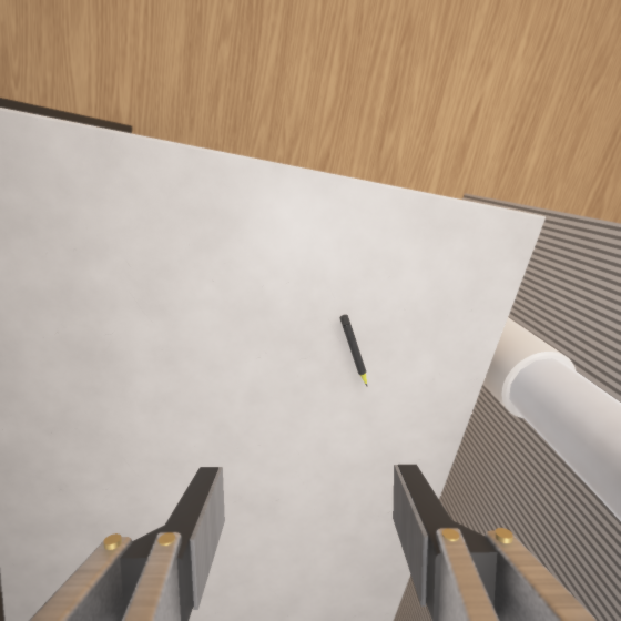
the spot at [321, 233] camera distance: 40.5 cm
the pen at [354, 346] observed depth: 44.2 cm
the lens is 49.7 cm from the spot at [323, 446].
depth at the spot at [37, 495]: 48.1 cm
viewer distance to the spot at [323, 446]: 49.7 cm
